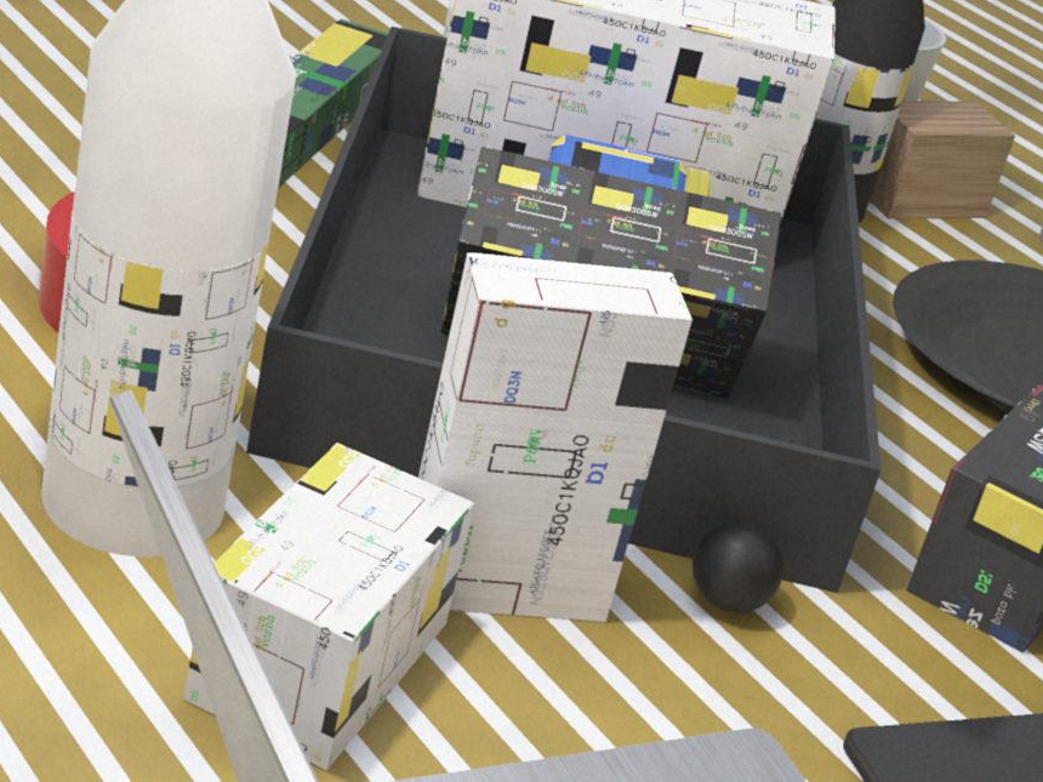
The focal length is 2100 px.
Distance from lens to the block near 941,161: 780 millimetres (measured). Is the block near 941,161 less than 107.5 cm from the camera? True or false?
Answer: true
